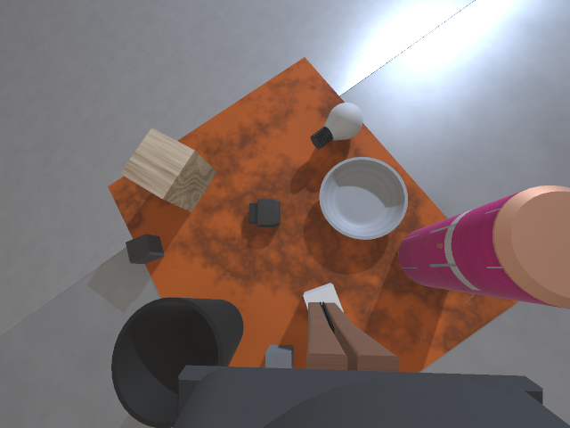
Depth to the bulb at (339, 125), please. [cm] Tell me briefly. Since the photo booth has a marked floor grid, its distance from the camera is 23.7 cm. The depth is 23.7 centimeters.
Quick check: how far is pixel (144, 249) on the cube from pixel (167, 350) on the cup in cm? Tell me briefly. 9.7 centimeters
